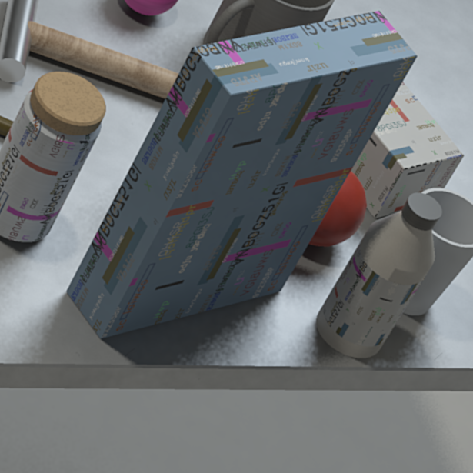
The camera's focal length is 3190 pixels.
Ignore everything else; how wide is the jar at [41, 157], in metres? ~0.06m
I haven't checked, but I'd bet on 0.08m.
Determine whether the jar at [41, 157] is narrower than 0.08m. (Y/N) Y
